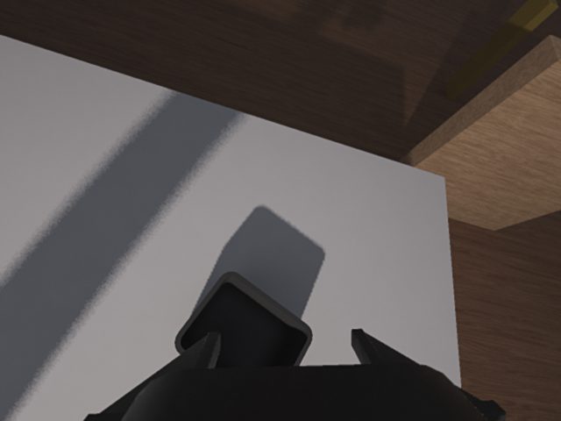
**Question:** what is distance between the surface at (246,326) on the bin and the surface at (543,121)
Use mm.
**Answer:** About 1257 millimeters

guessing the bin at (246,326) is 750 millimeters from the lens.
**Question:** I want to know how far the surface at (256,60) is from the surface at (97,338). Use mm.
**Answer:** About 1890 millimeters

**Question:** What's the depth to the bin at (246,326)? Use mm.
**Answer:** About 350 millimeters

